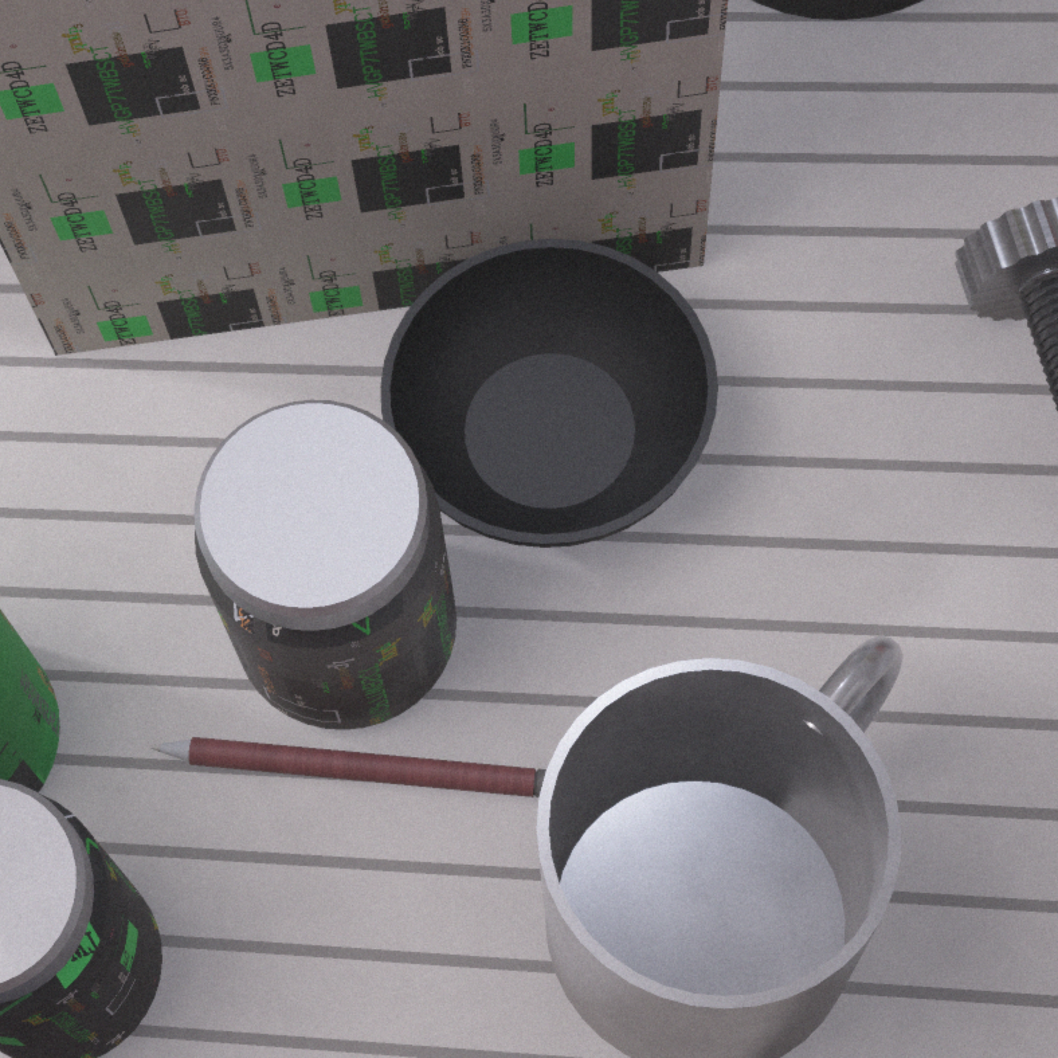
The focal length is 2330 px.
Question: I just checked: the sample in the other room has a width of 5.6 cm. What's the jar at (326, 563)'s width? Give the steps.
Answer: Distance ≈ 63.6 cm
Endpoints: (219, 613), (440, 514)
Apparent size = √((440 − 219)² + (613 − 514)²) = 242 px
Physical size = distance × apparent size ÷ focal length = 63.6 × 242 ÷ 2330 = 6.6 cm
